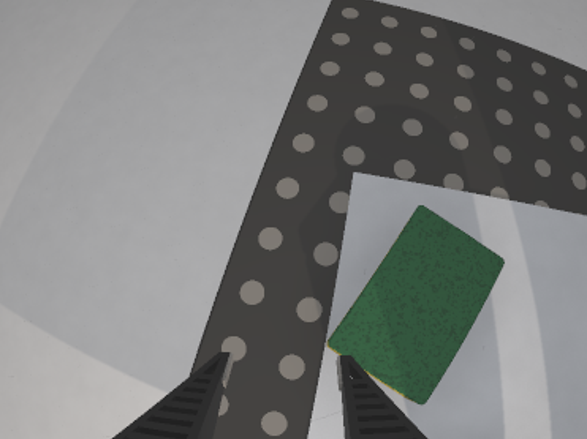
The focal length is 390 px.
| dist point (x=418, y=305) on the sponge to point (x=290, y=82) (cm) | 92.2 |
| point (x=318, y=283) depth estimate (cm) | 22.9 |
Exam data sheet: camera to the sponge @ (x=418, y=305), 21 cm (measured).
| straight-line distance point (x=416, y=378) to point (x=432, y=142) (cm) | 17 |
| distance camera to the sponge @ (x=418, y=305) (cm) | 21 |
